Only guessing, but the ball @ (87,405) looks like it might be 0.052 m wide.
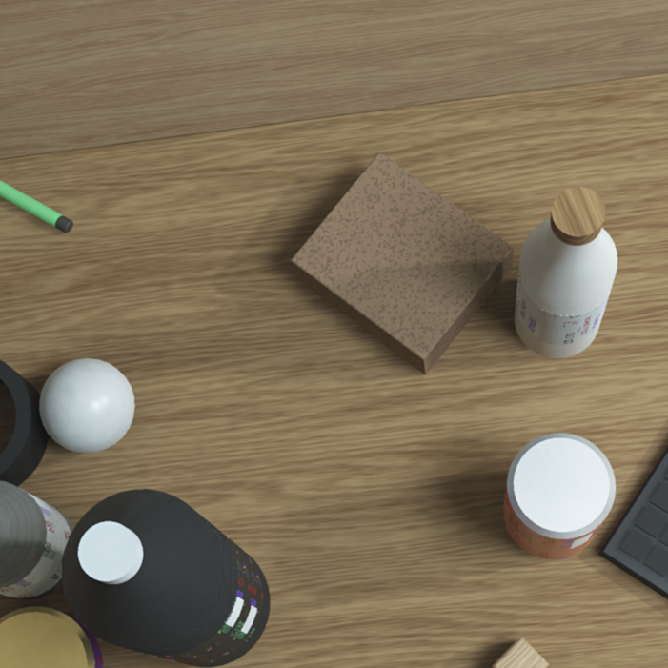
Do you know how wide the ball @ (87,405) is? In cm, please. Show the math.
Distance ≈ 107.7 cm
Edge pixels: (53, 439), (119, 373)
Apparent size = sqrt((119 - 53)^2 + (439 - 373)^2) = 93 px
Focal length ≈ 1560 px
Actual size = distance * apparent size / focal length = 107.7 * 93 / 1560 = 6.4 cm
